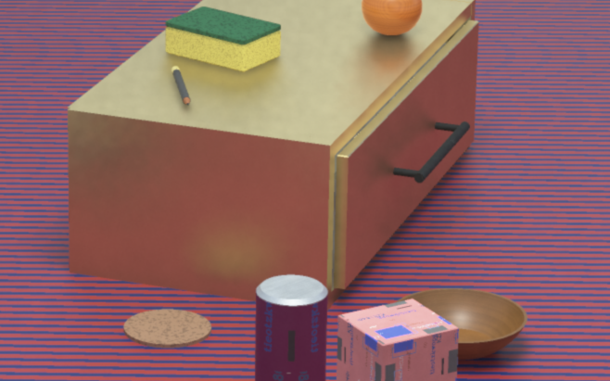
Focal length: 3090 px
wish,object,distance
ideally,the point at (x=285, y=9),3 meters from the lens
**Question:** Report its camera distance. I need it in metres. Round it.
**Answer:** 3.4 meters

